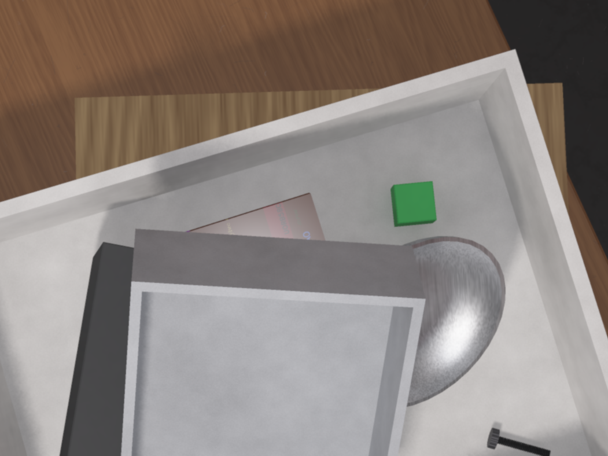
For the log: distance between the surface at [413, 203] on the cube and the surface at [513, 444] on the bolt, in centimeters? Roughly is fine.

It comes to 18 cm.

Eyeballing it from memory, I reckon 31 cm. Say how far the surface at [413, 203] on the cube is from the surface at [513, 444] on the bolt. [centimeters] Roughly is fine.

About 18 cm apart.

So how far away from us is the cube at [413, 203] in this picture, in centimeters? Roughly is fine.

101 cm.

